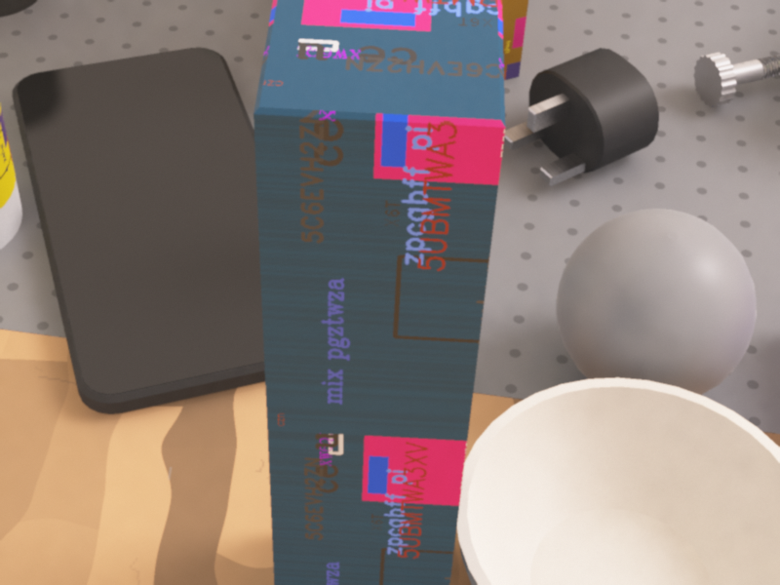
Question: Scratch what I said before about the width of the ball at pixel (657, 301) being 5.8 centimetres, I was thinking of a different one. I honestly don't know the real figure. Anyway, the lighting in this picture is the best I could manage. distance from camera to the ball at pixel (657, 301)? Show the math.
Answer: Physical size ≈ 5.5 cm
Endpoints: (558, 284), (755, 312)
Size in the image = sqrt((755 - 558)^2 + (312 - 284)^2) = 199 px
Focal length ≈ 1390 px
Distance = focal length * physical size / size in the image = 1390 * 5.5 / 199 = 38.4 cm
